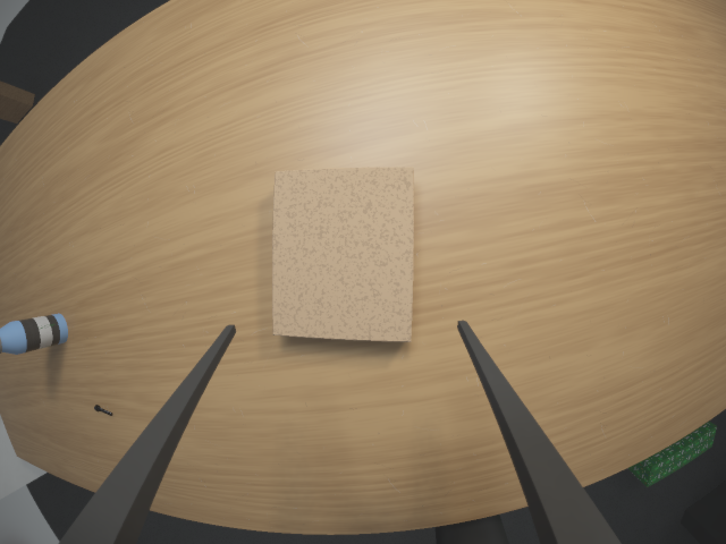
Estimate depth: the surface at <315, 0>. 10.5 inches
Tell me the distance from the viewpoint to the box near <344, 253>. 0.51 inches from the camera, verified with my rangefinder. That 0.51 inches doesn't fit this picture. I'd estimate 9.7 inches.
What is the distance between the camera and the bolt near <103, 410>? 12.4 inches
